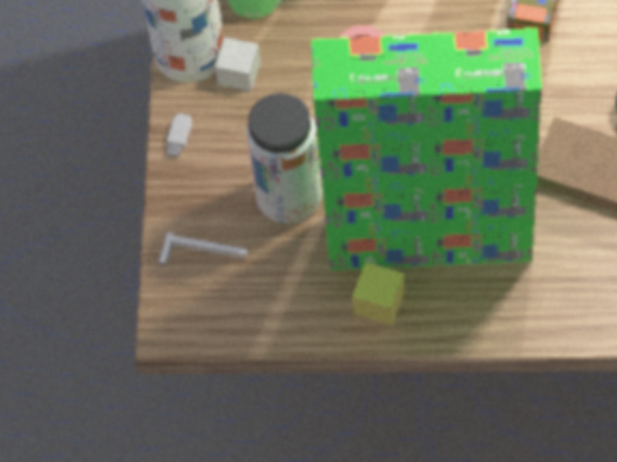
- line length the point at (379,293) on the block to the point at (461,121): 0.25 meters
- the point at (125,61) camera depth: 3.27 meters
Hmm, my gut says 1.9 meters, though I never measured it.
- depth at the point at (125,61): 3.27 meters
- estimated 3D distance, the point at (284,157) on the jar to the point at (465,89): 0.25 meters
